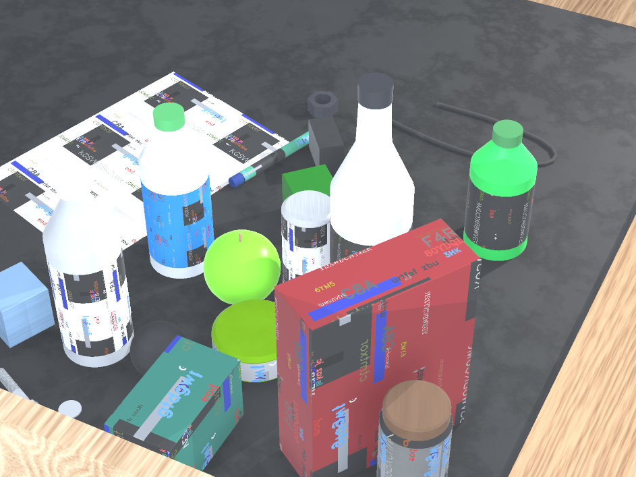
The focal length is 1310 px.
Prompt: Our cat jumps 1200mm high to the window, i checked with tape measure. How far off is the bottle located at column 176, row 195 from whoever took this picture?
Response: Roughly 1284mm

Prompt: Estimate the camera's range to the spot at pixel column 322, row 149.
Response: Roughly 1459mm

